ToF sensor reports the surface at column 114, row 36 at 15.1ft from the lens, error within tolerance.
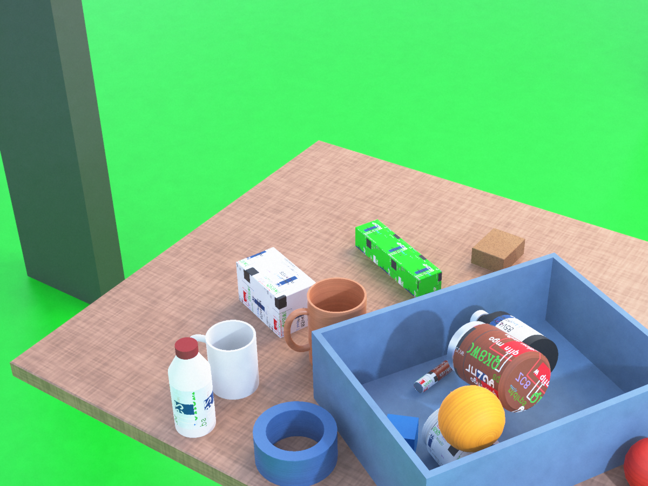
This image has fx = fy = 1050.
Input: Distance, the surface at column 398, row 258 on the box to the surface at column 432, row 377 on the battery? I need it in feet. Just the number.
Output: 0.9
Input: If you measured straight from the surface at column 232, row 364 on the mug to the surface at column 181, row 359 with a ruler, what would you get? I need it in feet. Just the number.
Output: 0.3
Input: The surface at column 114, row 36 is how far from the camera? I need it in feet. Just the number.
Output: 15.1
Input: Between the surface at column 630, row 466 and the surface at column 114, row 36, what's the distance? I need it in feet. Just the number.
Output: 12.3
